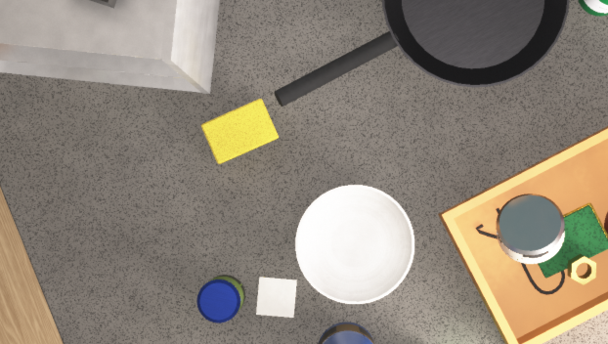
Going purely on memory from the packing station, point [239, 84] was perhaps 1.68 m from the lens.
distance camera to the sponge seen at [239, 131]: 2.2 m
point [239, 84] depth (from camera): 2.23 m
